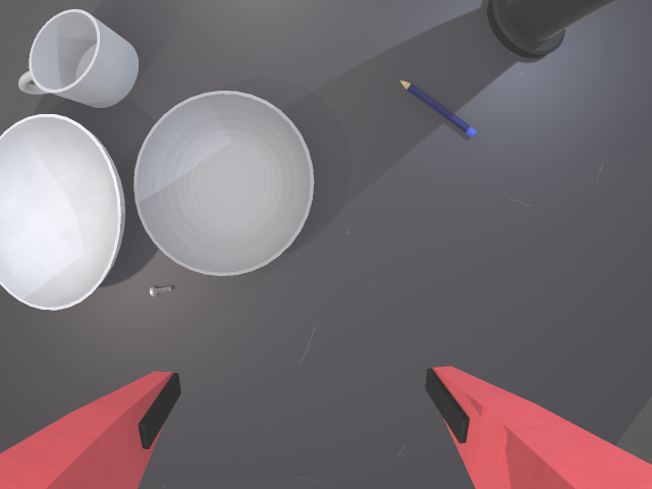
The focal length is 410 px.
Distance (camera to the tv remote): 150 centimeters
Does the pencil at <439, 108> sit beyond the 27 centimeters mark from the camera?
Yep
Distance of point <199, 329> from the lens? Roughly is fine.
About 41 centimeters from the camera.
